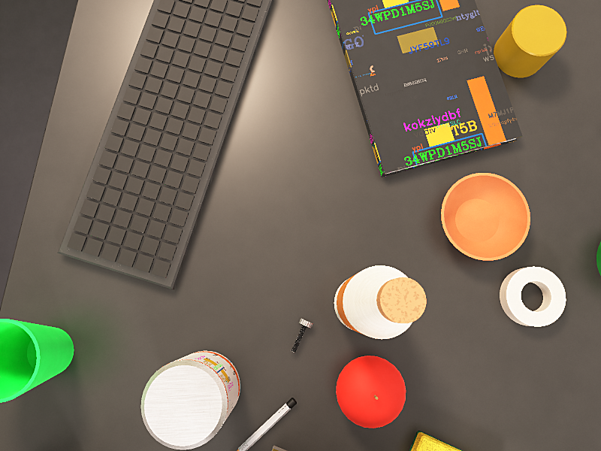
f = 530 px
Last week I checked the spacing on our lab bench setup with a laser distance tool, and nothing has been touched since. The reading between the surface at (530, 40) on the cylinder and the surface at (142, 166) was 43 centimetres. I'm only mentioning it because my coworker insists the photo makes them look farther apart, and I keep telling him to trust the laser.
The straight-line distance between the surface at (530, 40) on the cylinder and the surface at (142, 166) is 43 centimetres.
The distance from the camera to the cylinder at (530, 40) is 56 centimetres.
